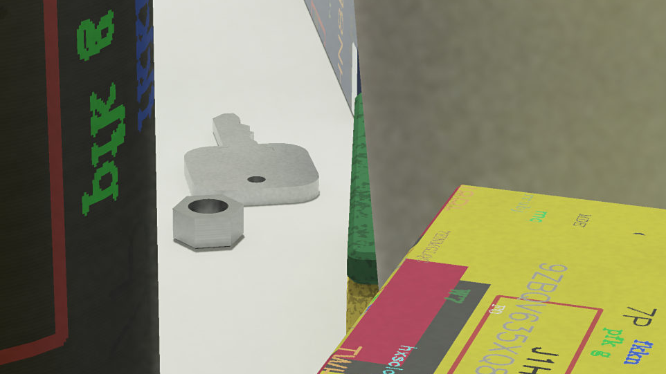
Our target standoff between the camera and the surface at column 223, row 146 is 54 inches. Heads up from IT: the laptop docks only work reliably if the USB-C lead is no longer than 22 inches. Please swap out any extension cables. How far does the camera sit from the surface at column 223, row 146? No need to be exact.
Around 21 inches.
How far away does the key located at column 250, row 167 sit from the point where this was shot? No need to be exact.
Around 20 inches.
